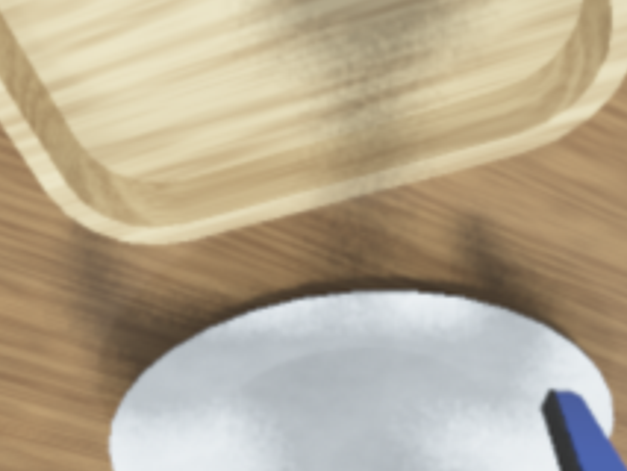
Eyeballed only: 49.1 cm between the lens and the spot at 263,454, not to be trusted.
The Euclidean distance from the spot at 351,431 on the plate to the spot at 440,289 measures 8.3 cm.
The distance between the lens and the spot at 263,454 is 34.9 cm.
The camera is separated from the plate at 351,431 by 34.1 cm.
